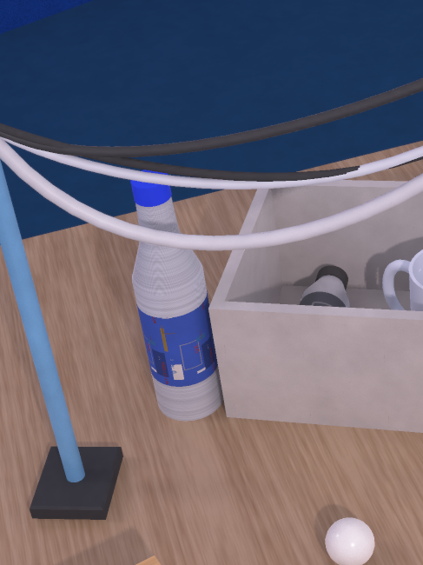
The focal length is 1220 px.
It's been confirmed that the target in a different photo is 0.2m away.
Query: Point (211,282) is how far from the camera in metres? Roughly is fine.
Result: 1.23
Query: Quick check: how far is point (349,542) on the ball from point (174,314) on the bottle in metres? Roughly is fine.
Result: 0.24
